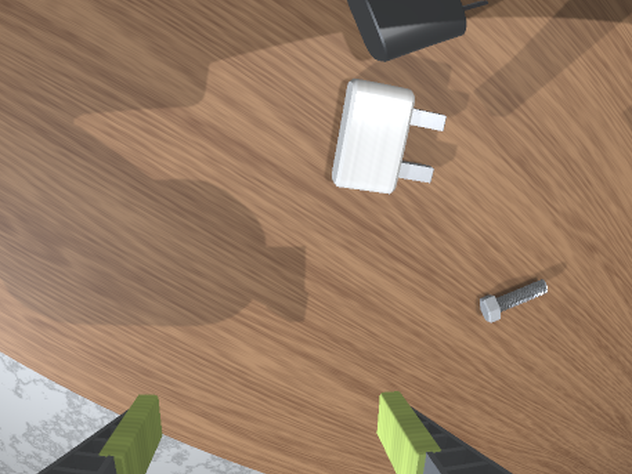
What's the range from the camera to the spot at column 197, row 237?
~7.2 in.

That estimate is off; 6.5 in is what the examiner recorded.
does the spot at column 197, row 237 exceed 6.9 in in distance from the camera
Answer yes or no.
No.

